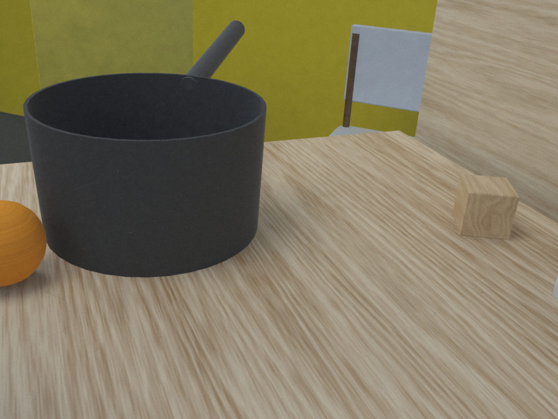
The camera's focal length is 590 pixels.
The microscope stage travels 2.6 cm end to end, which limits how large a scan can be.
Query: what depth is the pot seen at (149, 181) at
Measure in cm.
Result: 43.4 cm
